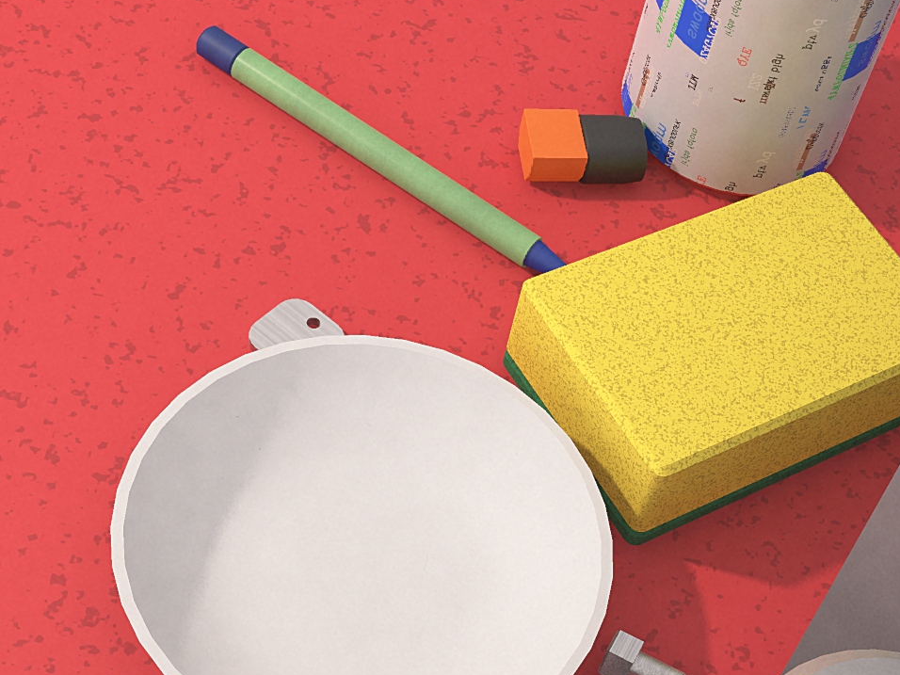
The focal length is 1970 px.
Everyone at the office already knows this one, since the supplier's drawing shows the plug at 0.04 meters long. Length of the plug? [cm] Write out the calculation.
Physical span = 4.0 cm (as stated)
So the length is 4.0 cm.
